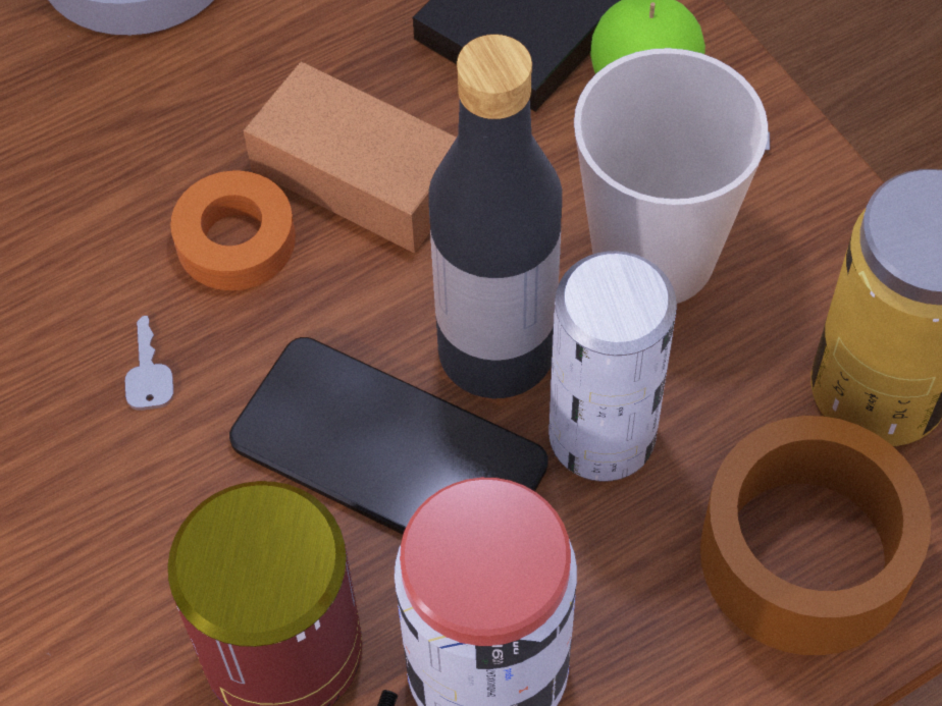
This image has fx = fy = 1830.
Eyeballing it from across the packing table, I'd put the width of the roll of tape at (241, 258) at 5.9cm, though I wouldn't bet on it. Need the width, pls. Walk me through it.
Depth ≈ 94.9 cm
Edge pixels: (174, 241), (291, 220)
Apparent size = sqrt((291 - 174)^2 + (241 - 220)^2) = 119 px
True size = depth * apparent size / focal length = 94.9 * 119 / 1830 = 6.2 cm
